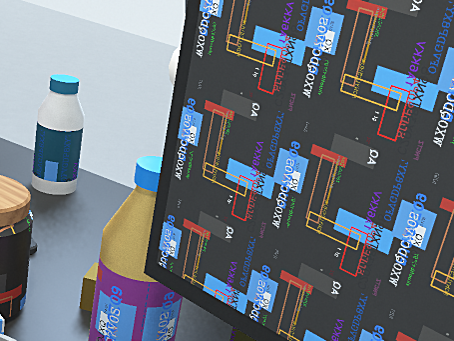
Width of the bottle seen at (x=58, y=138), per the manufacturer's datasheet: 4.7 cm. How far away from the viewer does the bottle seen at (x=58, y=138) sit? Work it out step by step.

Physical span ≈ 4.7 cm (given)
Edge pixels: (35, 131), (81, 137)
Span in pixels = sqrt((81 - 35)^2 + (137 - 131)^2) = 46 px
Focal length ≈ 780 px
Depth = focal length * physical span / span in pixels = 780 * 4.7 / 46 = 79.7 cm
